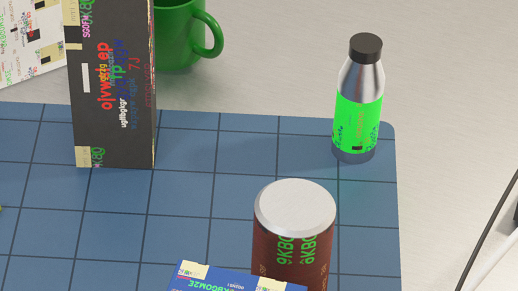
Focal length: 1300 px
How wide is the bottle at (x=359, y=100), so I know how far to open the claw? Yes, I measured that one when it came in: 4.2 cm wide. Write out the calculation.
Actual size = 4.2 cm (given)
Answer: 4.2 cm
